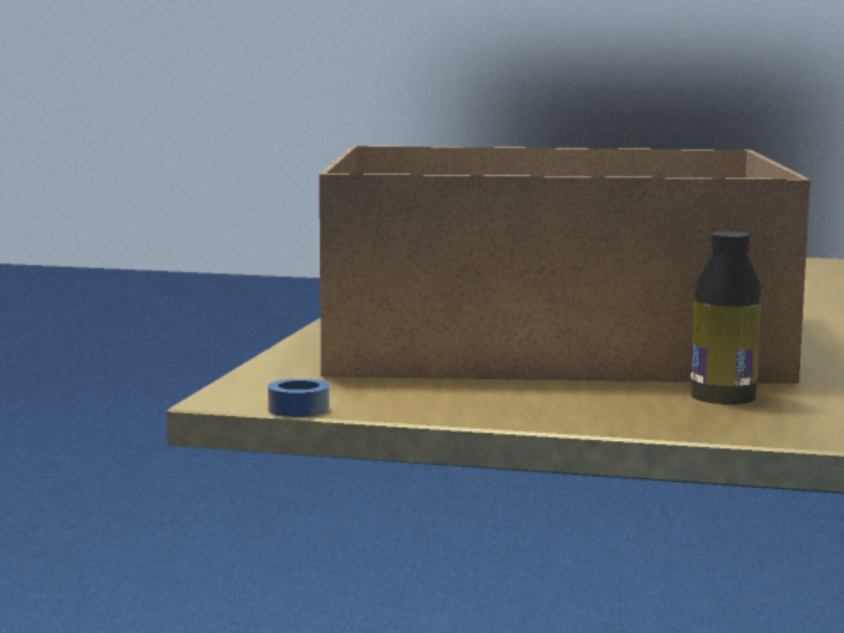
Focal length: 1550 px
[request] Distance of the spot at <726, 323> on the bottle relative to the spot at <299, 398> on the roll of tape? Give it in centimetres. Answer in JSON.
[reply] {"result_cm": 33.6}
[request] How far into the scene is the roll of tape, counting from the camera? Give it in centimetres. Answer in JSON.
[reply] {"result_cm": 116.5}
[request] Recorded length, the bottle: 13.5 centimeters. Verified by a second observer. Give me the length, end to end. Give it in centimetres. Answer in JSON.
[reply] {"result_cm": 13.5}
